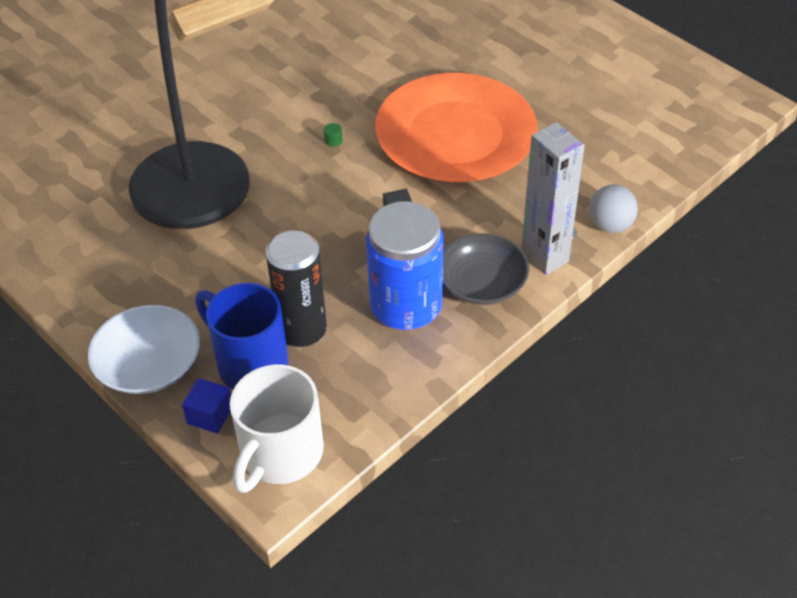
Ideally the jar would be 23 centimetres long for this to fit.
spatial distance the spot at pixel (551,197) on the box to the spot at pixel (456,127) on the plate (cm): 28.7
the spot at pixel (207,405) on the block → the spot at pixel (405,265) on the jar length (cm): 23.9
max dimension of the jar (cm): 14
